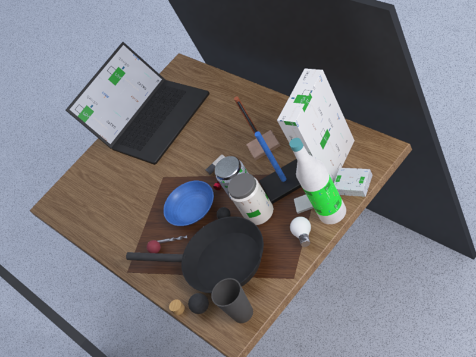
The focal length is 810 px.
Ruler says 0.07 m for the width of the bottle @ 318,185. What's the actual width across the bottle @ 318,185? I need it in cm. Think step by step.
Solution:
Actual size: about 7.0 cm (as stated)
Answer: 7.0 cm
